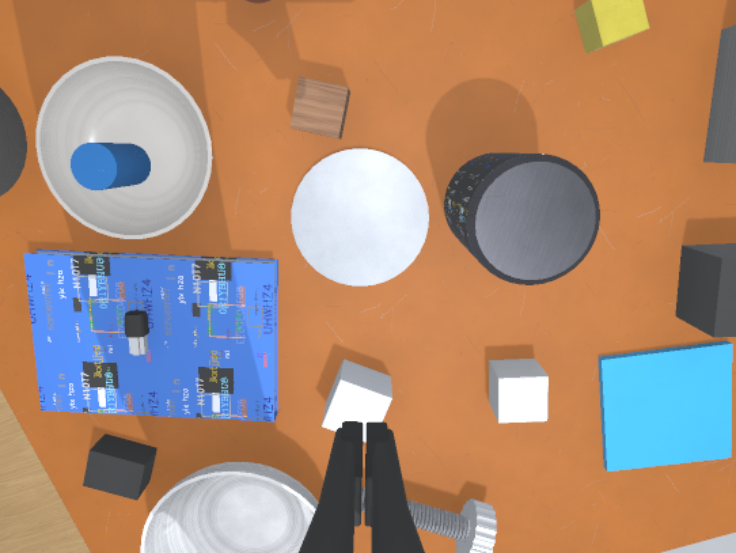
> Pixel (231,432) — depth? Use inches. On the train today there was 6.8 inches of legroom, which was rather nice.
~17.9 inches
